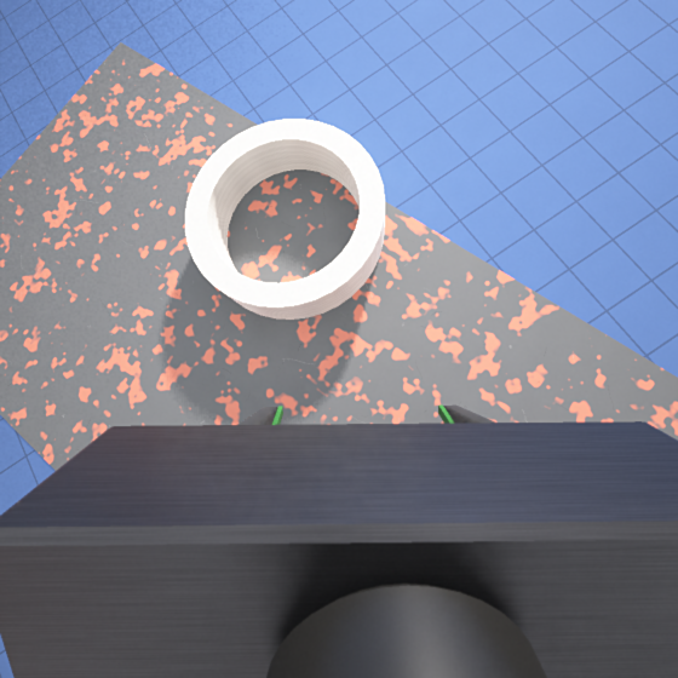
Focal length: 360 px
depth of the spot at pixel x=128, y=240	21 centimetres.
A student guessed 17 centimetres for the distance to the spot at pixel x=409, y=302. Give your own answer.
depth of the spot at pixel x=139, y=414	19 centimetres.
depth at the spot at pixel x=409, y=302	19 centimetres.
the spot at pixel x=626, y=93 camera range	19 centimetres.
